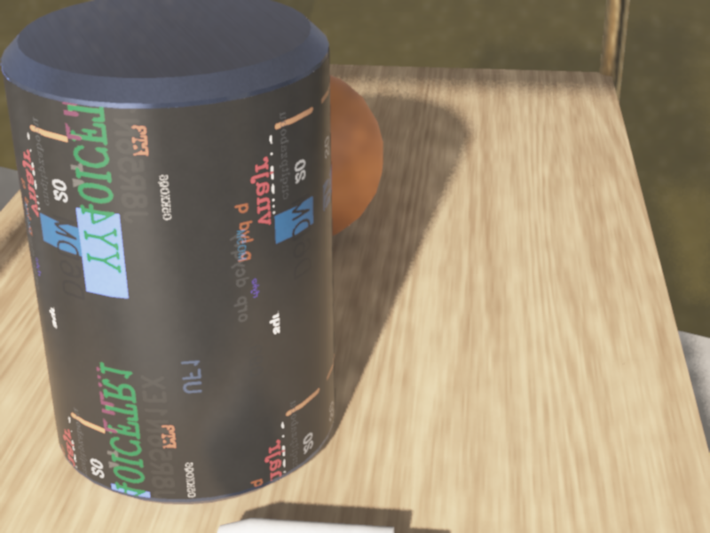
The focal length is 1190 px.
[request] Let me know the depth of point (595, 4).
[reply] 409 centimeters.
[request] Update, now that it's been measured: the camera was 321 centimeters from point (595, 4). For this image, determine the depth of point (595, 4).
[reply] 321 centimeters.
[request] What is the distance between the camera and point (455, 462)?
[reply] 24 centimeters.
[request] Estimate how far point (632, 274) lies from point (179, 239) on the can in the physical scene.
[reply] 15 centimeters.
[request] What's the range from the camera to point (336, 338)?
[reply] 28 centimeters.
